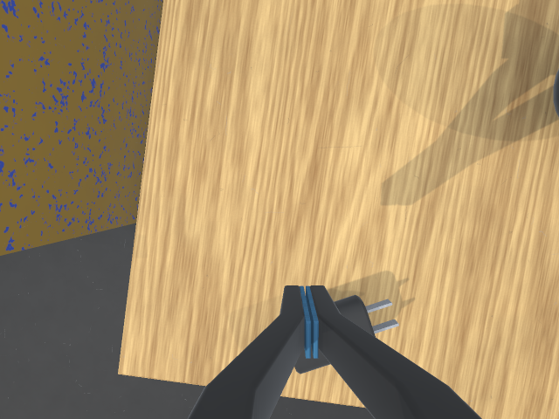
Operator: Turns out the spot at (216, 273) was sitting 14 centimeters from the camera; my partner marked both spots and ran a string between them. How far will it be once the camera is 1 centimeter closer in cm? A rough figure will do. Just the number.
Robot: 13
